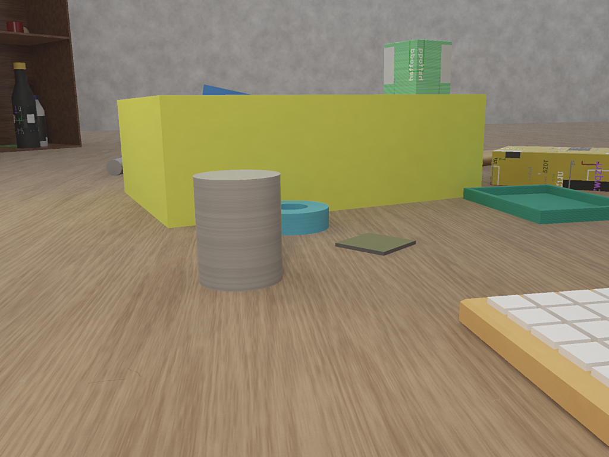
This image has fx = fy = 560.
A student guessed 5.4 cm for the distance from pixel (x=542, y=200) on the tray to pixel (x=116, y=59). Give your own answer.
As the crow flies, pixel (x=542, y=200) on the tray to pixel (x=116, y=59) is 269.6 cm.
